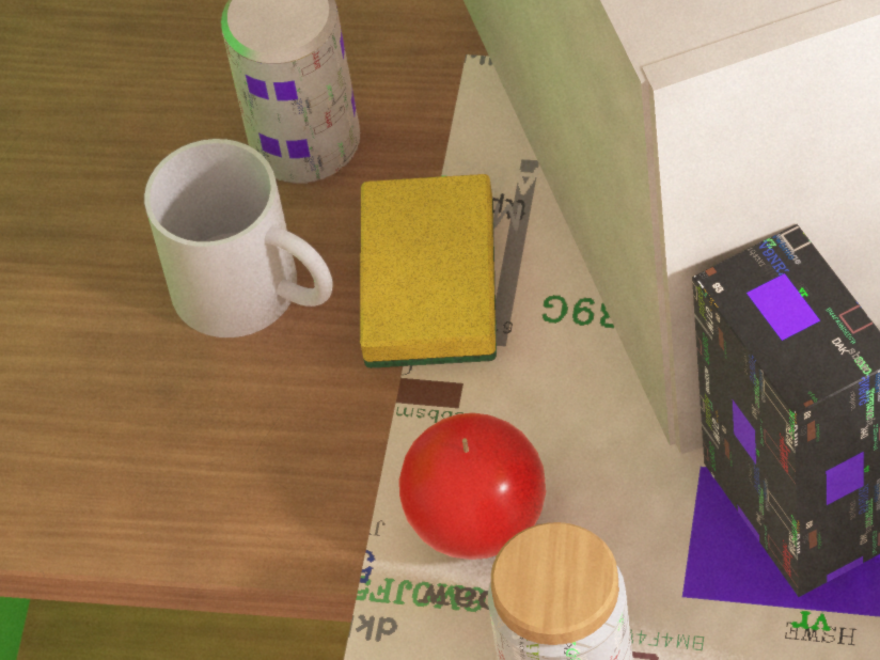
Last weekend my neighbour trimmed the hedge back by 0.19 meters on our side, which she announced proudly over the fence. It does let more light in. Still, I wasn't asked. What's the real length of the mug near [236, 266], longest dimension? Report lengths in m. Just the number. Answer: 0.11
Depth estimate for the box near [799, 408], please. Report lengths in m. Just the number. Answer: 1.66
